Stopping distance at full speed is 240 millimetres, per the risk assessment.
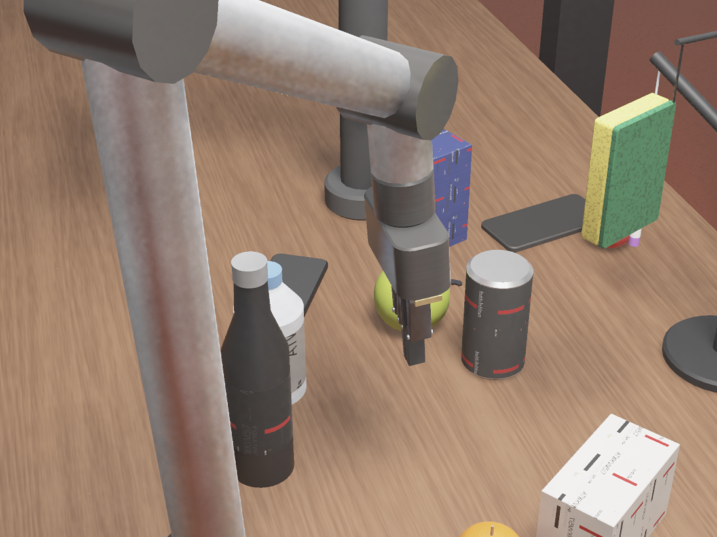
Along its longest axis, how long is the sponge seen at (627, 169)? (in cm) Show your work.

Distance from the camera: about 97.7 cm
Opposite edges: (615, 242), (637, 99)
Span in the image = sqrt((637 - 615)^2 + (242 - 99)^2) = 145 px
Focal length: about 1180 px
Physical span = distance from the camera * span in the image / focal length = 97.7 * 145 / 1180 = 12.0 cm
